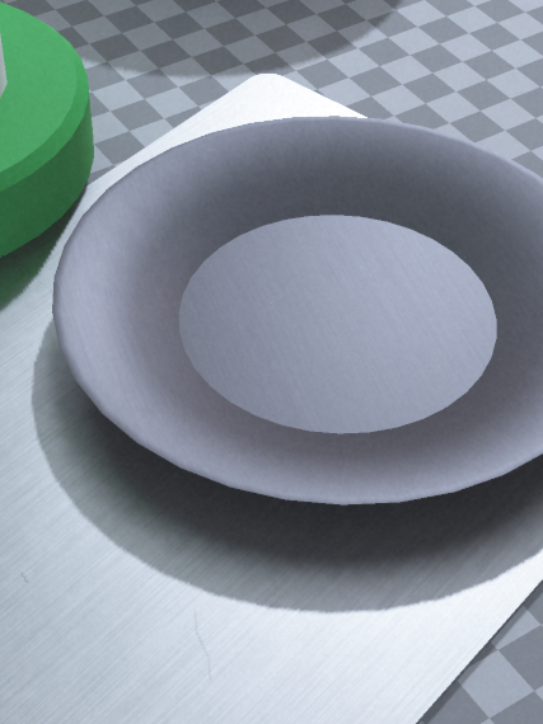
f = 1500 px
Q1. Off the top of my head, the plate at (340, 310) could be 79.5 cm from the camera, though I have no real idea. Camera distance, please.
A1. 50.2 cm

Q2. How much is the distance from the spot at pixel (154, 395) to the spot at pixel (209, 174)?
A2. 10.9 cm

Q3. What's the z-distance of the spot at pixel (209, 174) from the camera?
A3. 53.8 cm

